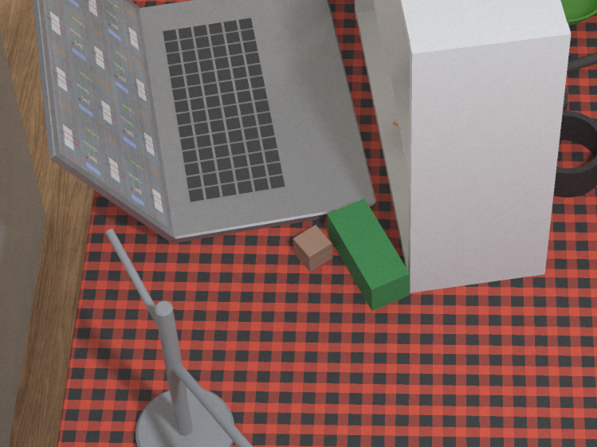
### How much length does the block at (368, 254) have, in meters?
0.12 m.

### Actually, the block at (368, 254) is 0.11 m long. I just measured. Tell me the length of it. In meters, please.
0.11 m.

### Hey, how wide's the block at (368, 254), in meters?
0.05 m.

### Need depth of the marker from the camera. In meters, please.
2.12 m.

